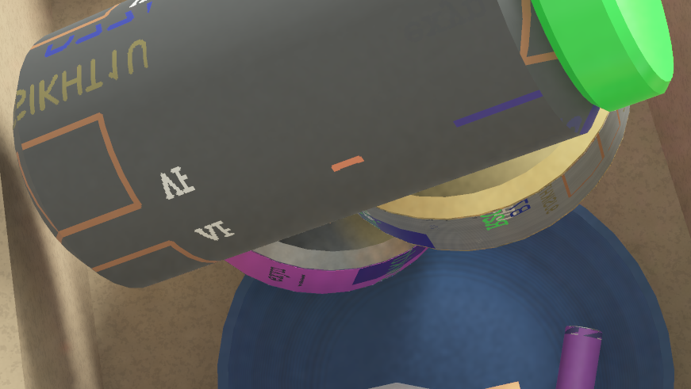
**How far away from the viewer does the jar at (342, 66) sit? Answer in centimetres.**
Close to 29.6 cm.

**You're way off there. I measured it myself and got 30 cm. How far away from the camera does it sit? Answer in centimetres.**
It's 30 cm away.

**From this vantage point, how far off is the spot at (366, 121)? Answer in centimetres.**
That's 30.3 cm.

